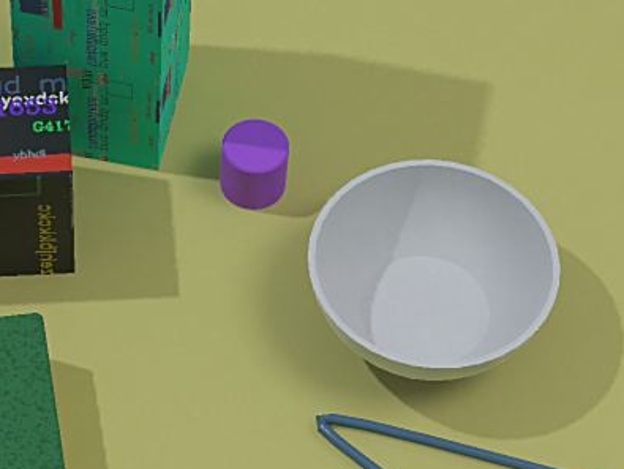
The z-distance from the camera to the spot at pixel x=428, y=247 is 119.1 cm.
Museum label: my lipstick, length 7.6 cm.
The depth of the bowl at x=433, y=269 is 118.8 cm.
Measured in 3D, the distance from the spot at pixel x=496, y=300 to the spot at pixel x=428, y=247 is 4.2 cm.
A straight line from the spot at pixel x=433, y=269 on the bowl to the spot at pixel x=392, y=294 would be 2.4 cm long.
